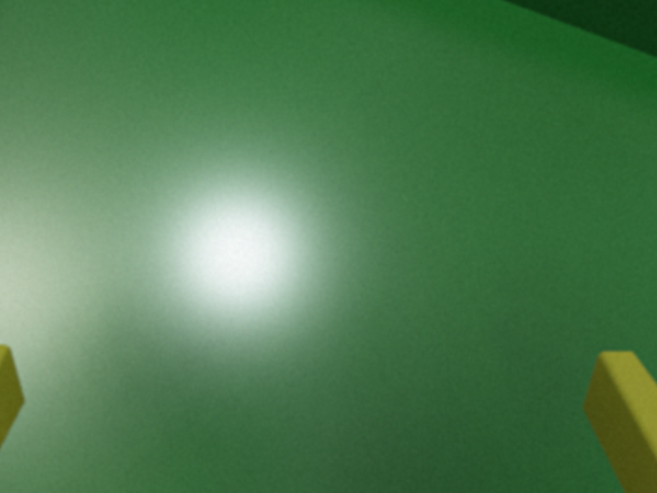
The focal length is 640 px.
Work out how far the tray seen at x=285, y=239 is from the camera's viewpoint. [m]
0.178 meters.
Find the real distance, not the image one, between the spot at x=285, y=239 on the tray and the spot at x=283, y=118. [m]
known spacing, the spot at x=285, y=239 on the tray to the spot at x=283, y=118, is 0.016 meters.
0.016 meters.
